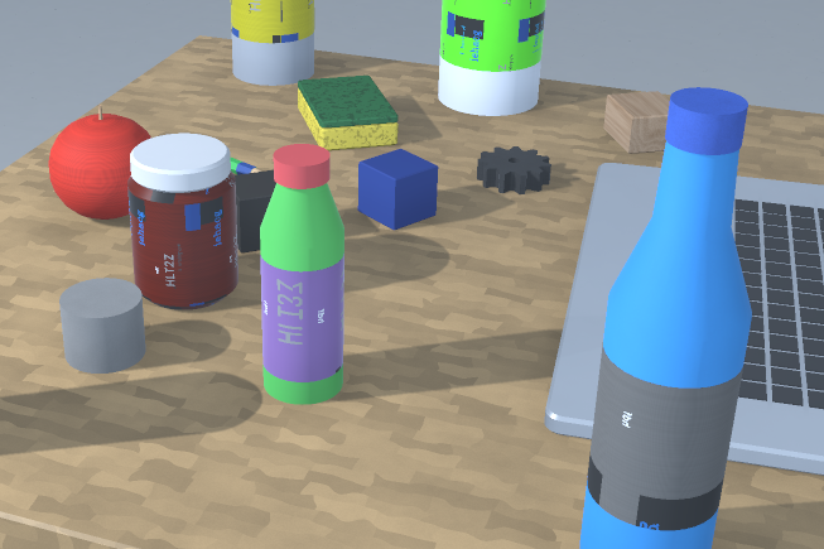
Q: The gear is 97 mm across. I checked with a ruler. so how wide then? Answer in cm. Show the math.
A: True size = 9.7 cm (from the question)
No estimate is needed, so the answer is 9.7 cm.
